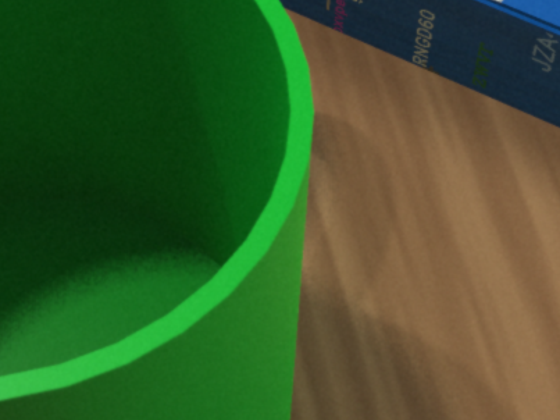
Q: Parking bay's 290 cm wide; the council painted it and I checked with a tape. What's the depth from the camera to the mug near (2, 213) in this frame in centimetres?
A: The mug near (2, 213) sits about 28.6 centimeters away.
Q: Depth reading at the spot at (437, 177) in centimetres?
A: 29.9 centimeters.
